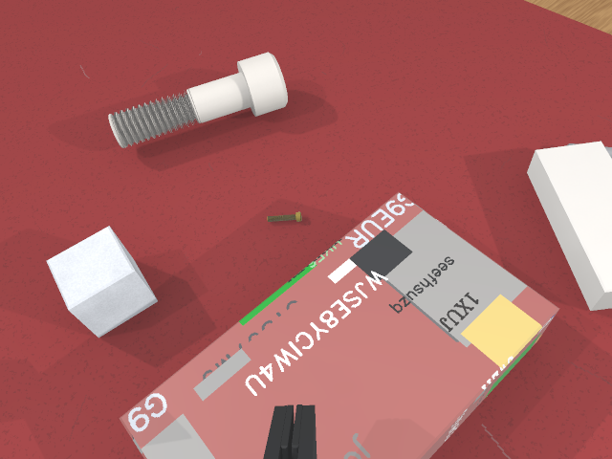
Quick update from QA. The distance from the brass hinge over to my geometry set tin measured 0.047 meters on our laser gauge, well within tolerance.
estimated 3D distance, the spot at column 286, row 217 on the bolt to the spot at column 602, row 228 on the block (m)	0.137
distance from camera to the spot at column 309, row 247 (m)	0.237
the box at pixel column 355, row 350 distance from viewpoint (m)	0.174
